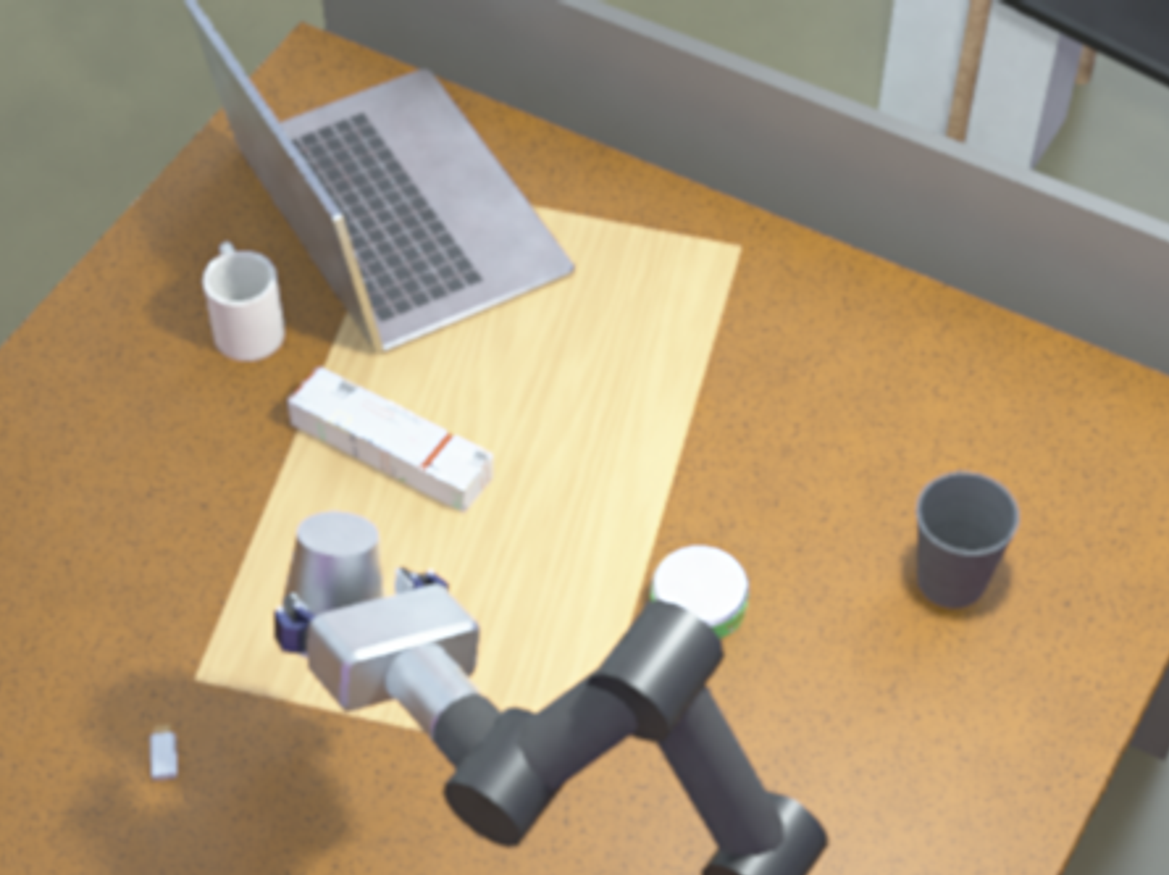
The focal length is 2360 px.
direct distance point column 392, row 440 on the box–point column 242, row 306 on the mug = 0.19 meters.
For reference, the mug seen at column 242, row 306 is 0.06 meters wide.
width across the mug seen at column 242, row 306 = 0.06 meters.
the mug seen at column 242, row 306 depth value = 2.08 meters.
